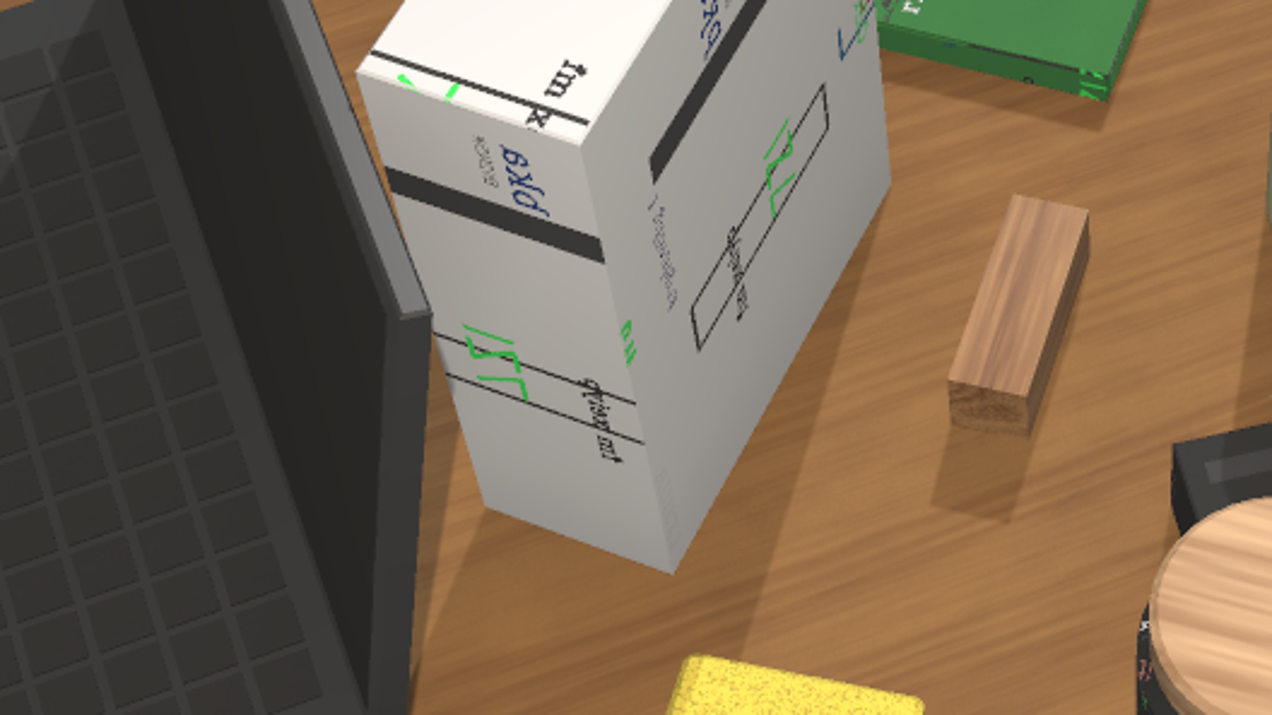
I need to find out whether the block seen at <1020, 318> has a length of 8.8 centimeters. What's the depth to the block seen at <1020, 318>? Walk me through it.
True size ≈ 7.4 cm
Endpoints: (981, 429), (1057, 203)
Apparent size = sqrt((1057 - 981)^2 + (429 - 203)^2) = 238 px
Focal length ≈ 3280 px
Distance from the camera = focal length * true size / apparent size = 3280 * 7.4 / 238 = 102.0 cm
